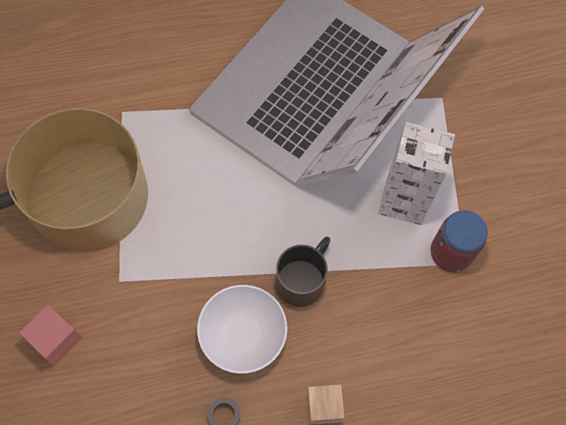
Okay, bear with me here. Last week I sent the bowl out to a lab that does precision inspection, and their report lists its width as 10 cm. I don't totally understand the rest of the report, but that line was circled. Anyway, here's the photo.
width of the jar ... 5 cm
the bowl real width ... 10 cm
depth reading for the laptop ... 104 cm
